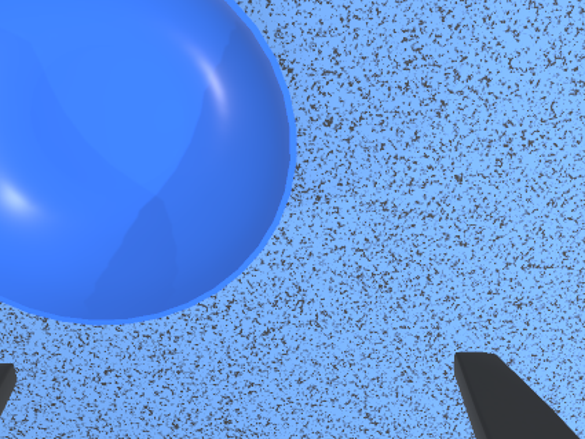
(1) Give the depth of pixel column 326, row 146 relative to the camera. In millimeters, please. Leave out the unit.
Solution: 386
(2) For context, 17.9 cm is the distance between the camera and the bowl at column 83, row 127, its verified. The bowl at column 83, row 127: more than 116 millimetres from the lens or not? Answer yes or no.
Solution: yes
